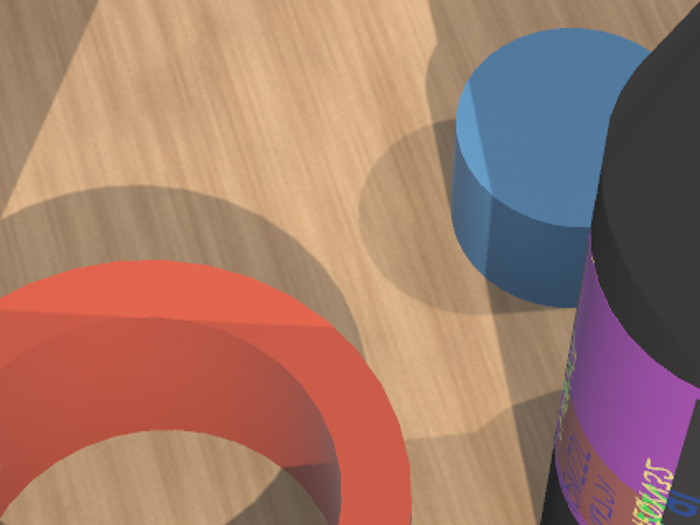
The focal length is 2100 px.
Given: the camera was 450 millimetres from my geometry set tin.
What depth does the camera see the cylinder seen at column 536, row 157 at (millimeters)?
443 millimetres
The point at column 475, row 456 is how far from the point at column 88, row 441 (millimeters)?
82 millimetres
